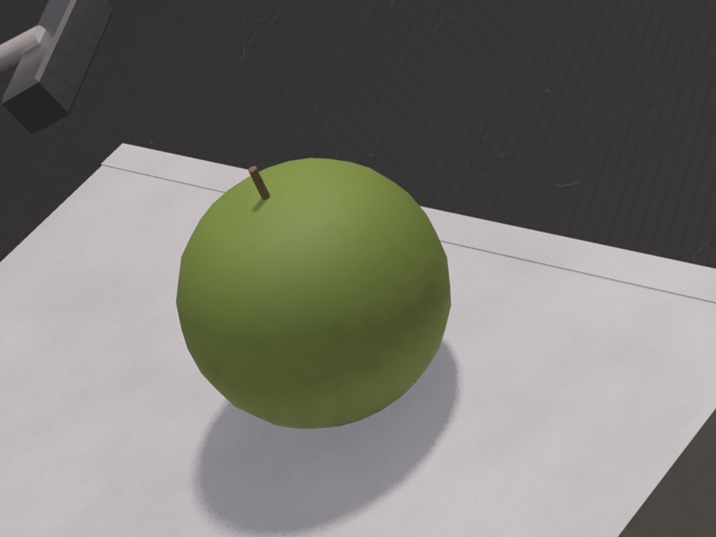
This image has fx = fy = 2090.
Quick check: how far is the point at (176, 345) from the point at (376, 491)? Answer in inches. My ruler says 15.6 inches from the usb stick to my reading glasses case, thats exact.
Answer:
4.5 inches
